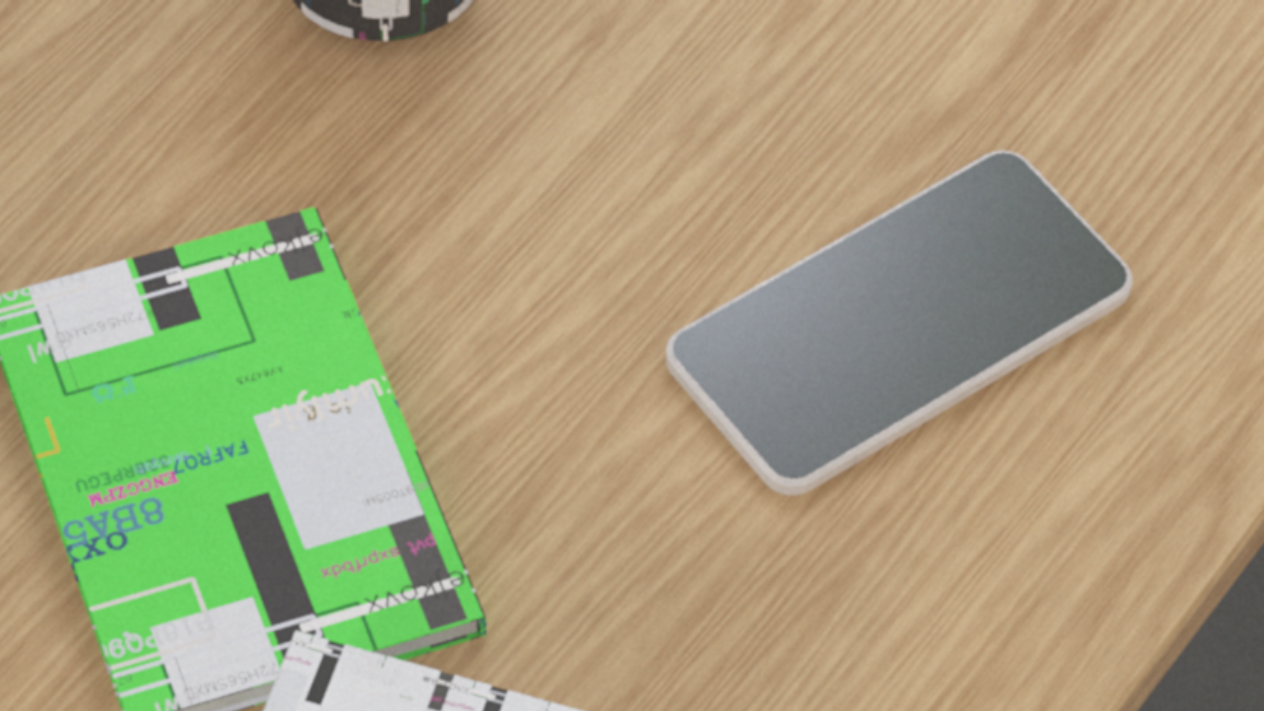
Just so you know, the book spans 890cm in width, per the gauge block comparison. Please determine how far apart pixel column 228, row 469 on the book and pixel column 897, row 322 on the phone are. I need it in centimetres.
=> around 23cm
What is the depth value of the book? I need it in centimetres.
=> around 121cm
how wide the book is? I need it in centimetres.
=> 890cm can't be right. It looks like about 12cm.
